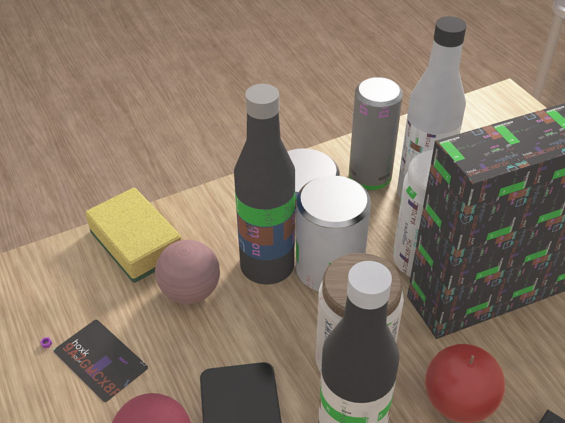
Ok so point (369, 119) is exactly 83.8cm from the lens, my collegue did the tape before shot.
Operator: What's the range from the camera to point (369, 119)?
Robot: Depth: 83.8cm.
